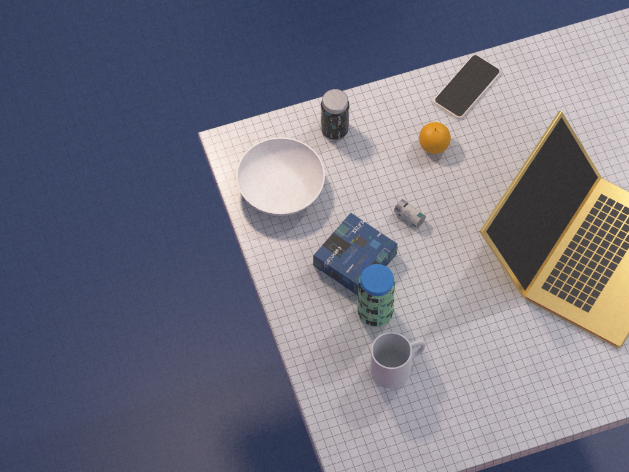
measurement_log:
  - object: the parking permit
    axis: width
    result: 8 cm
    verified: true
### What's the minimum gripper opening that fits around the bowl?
Looks like 19 cm.

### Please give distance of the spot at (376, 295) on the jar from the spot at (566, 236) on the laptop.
I get 47 cm.

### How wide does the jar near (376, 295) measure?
Maybe 7 cm.

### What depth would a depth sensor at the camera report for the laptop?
About 514 cm.

